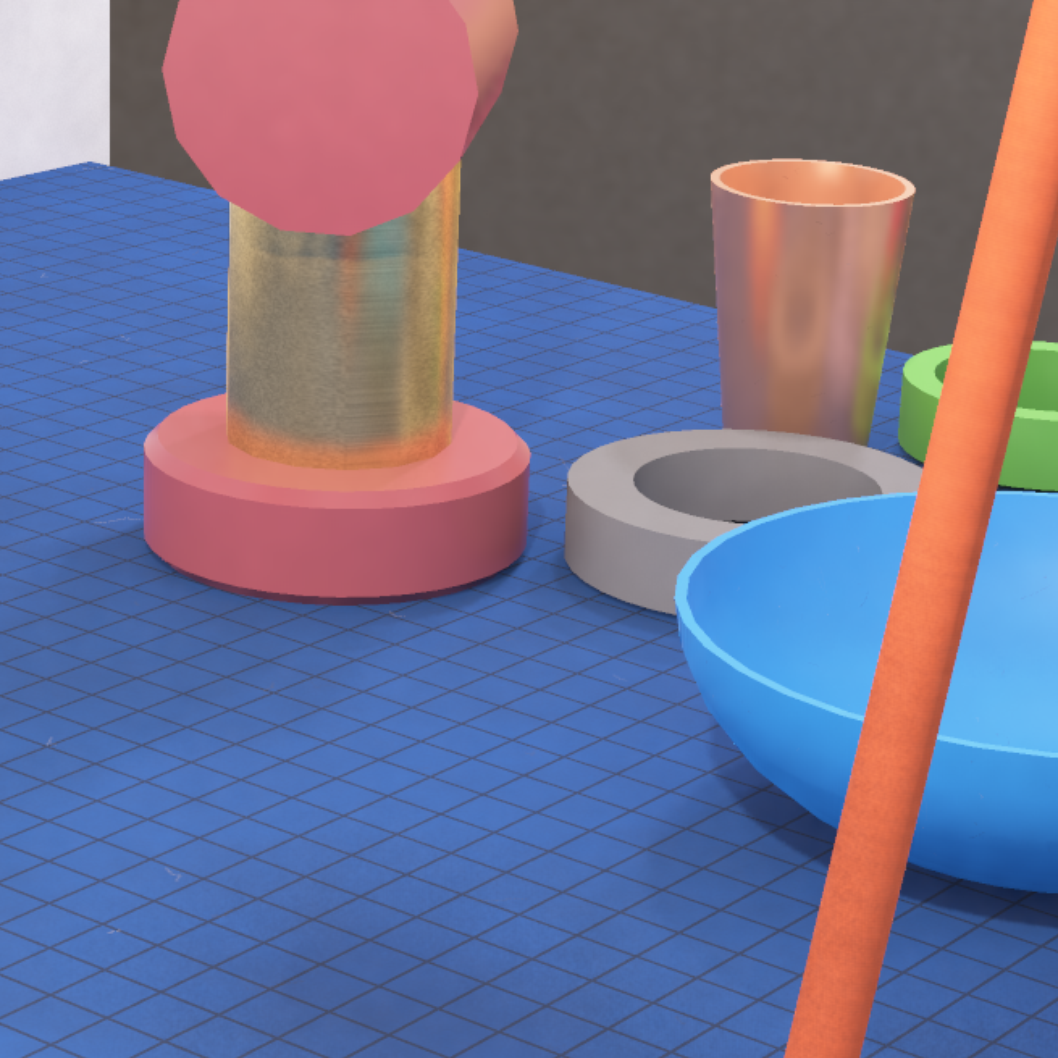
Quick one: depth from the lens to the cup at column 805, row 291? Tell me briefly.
Looks like 1156 mm.
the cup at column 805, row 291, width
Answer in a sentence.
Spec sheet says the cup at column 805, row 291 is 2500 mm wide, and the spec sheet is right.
About 57 mm, going by the photo. Is 2500 mm a typo?
